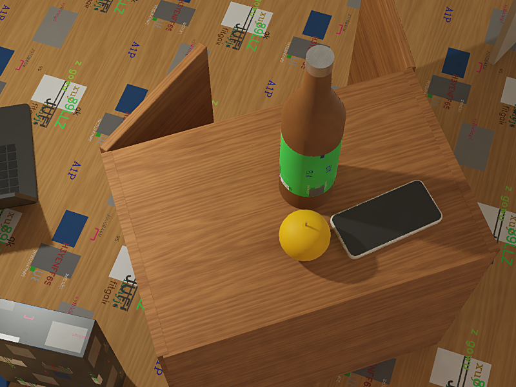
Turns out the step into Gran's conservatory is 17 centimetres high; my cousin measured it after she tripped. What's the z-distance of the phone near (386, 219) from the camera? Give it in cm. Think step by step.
Real span: about 6.7 cm
Edges: (376, 197), (396, 241)
Span in the image = sqrt((396 - 376)^2 + (241 - 197)^2) = 48 px
Focal length: about 850 px
Depth = focal length * real span / span in the image = 850 * 6.7 / 48 = 118.6 cm
